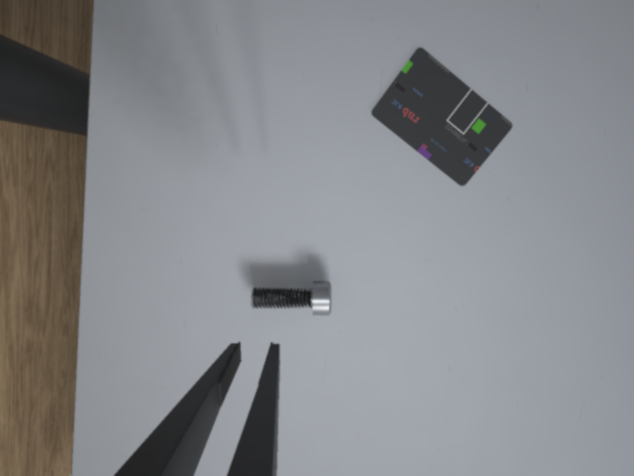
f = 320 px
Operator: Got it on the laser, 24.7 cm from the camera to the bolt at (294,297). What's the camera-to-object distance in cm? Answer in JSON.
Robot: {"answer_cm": 24.7}
